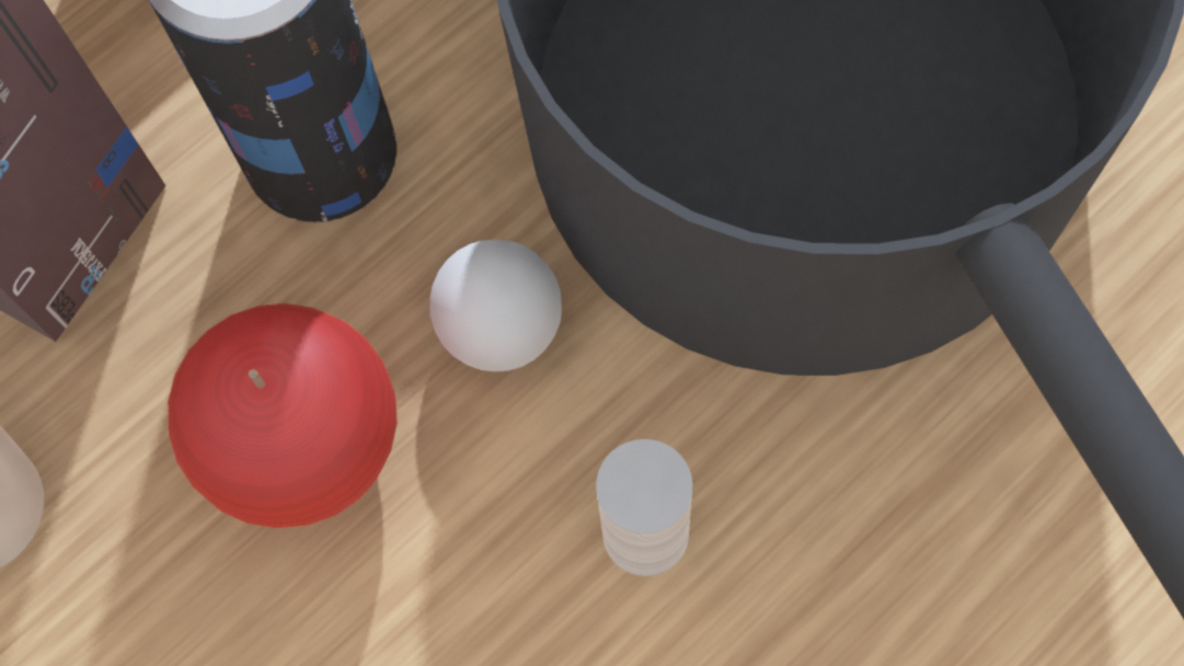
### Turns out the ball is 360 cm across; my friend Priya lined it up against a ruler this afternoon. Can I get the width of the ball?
It looks closer to 4.2 cm, so I'd double-check that 360 cm.

